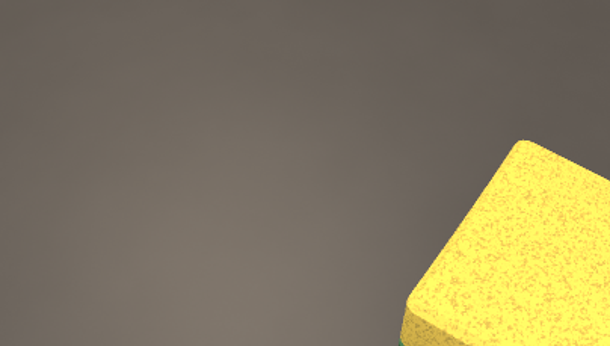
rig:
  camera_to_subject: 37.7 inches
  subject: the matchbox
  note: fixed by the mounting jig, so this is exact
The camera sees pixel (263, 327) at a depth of 6.8 inches.
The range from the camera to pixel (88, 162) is 8.6 inches.
